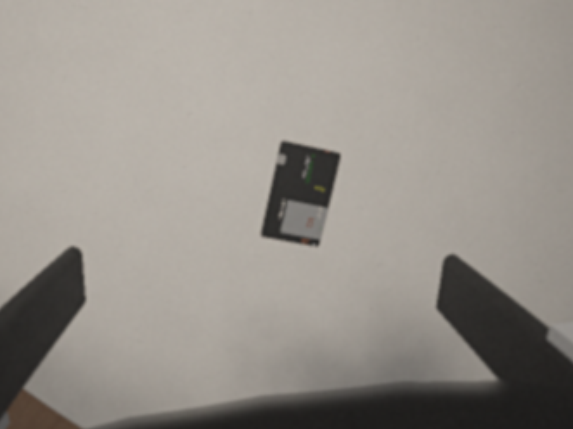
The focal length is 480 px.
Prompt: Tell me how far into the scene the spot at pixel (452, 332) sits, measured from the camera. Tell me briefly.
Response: 467 millimeters, roughly.

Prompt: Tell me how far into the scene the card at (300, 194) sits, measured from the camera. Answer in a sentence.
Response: Its depth is about 412 millimeters.

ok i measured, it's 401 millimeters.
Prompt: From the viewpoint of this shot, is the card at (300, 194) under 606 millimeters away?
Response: Yes

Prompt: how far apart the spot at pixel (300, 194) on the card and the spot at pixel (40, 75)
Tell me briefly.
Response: 242 millimeters

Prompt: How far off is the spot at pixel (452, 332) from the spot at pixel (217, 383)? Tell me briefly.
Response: Straight line: 236 millimeters.

